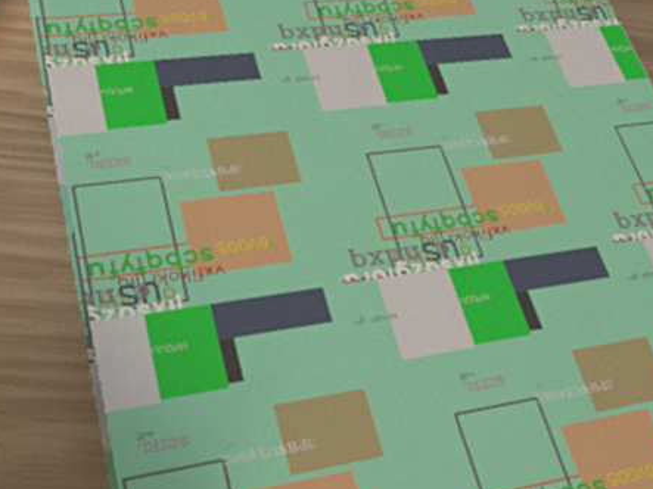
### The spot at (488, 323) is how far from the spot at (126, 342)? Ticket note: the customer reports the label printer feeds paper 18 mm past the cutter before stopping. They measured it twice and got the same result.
67 mm

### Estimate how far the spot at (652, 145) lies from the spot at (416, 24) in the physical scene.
59 mm

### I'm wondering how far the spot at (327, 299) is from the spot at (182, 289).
27 mm

